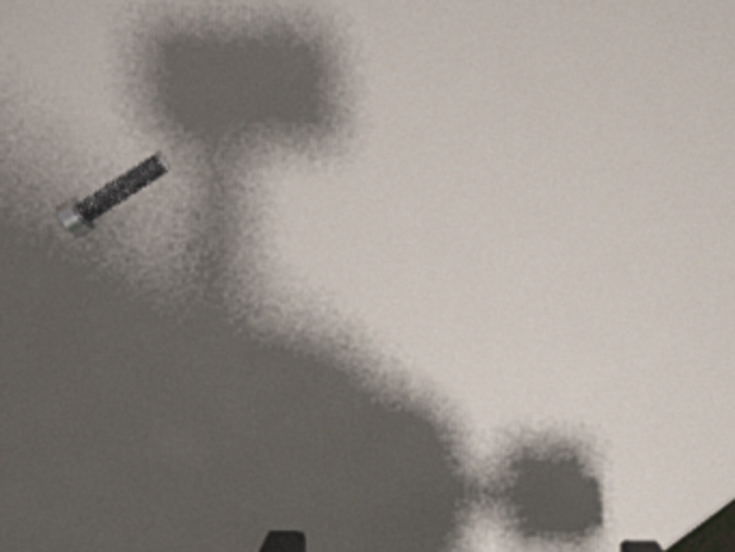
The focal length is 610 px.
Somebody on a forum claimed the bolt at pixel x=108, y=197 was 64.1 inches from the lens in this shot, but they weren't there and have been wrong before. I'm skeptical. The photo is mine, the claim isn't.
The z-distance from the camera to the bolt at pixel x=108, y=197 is 8.4 inches.
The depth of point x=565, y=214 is 7.9 inches.
